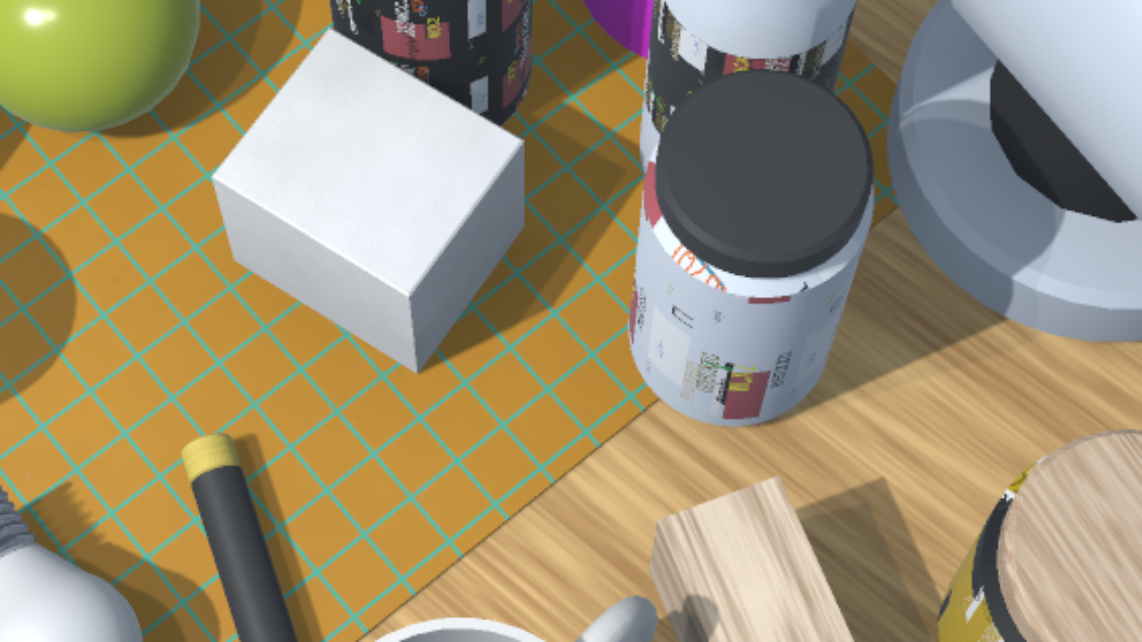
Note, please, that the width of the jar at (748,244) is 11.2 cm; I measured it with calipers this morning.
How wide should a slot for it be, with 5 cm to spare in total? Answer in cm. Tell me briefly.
Going by the figure you gave, it's 16.2 cm.
